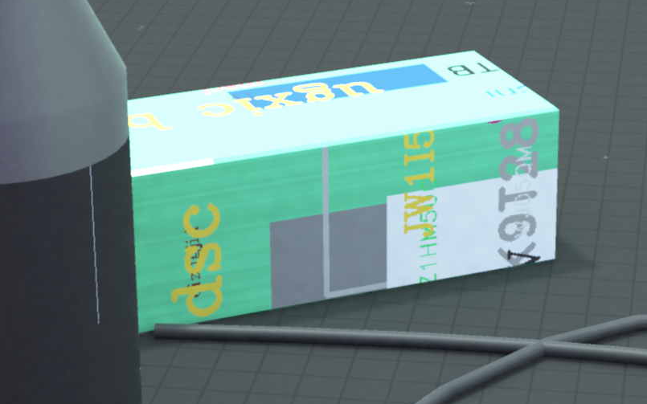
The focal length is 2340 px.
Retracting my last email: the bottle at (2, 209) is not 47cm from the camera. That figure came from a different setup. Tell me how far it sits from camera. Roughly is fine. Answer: 42cm
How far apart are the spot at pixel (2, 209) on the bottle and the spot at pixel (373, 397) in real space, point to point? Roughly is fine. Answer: 11cm
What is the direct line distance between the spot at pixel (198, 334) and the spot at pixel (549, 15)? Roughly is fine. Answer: 26cm
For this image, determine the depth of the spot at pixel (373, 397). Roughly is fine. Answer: 50cm
